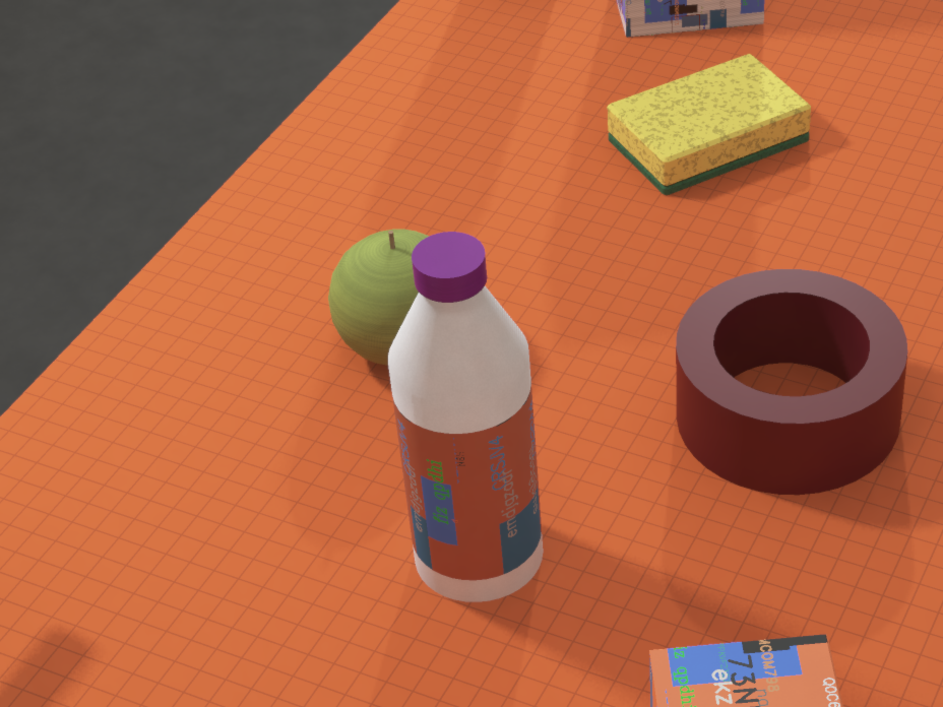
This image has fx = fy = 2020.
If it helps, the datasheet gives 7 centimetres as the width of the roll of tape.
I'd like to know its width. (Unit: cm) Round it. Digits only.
7
